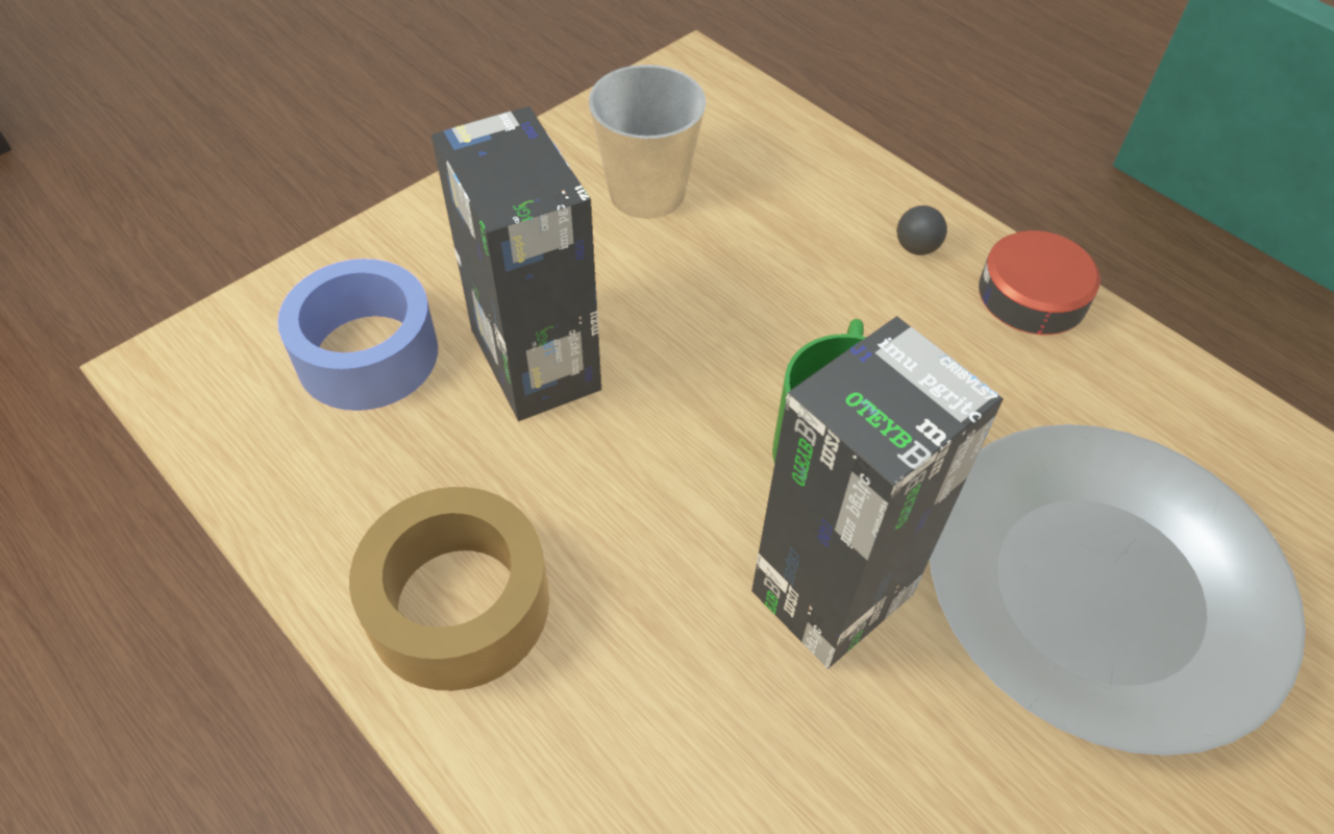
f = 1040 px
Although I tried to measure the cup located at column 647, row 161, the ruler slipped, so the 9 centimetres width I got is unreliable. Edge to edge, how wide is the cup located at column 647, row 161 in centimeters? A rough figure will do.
8 centimetres.
